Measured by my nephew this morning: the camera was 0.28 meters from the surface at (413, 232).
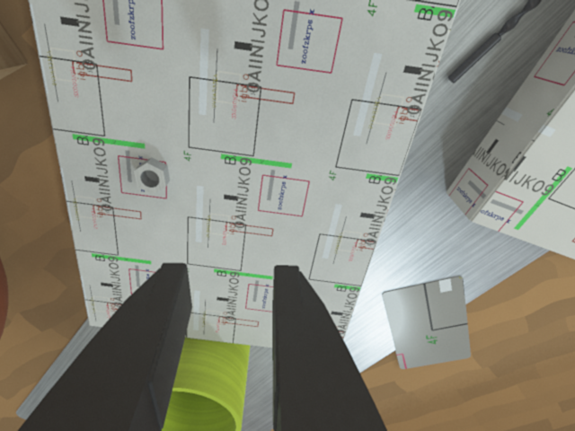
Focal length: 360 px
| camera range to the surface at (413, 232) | 0.28 meters. |
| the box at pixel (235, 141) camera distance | 0.184 meters. |
